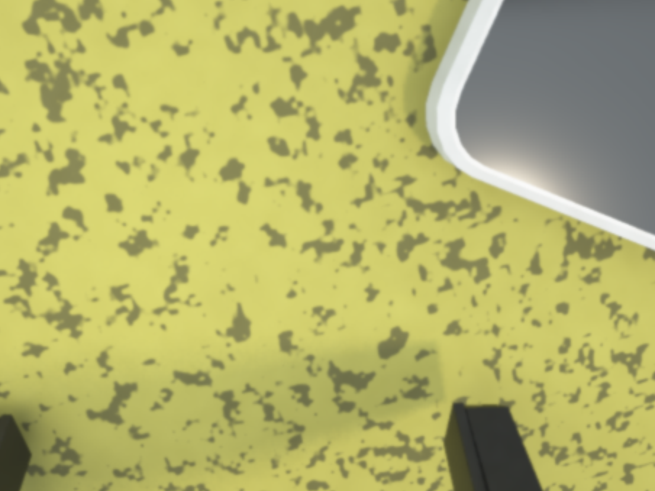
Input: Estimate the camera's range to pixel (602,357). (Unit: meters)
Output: 0.117 m.
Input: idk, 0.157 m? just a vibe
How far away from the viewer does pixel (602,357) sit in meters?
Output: 0.117 m.
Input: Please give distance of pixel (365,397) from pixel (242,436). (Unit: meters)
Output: 0.022 m.
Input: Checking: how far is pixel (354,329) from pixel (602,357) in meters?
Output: 0.046 m.
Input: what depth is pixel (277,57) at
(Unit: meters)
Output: 0.091 m.
